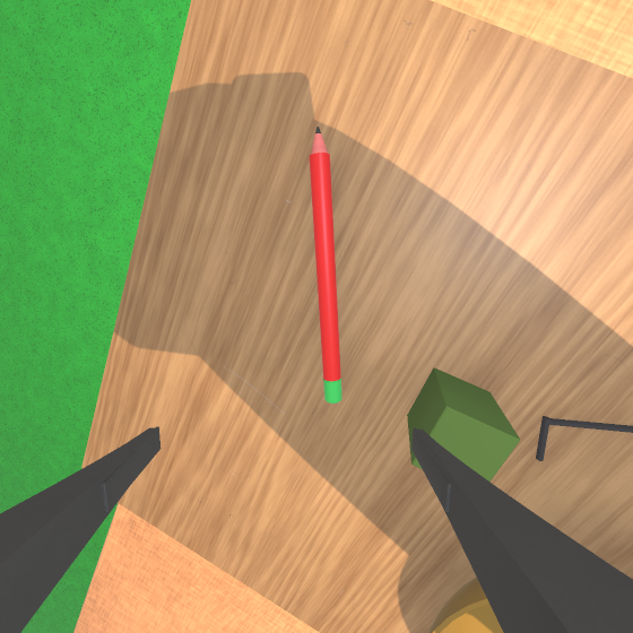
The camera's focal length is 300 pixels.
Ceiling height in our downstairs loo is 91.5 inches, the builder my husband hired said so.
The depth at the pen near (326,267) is 6.4 inches.
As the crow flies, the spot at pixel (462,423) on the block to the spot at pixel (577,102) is 5.8 inches.
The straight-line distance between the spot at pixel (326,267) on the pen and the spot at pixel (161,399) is 6.4 inches.
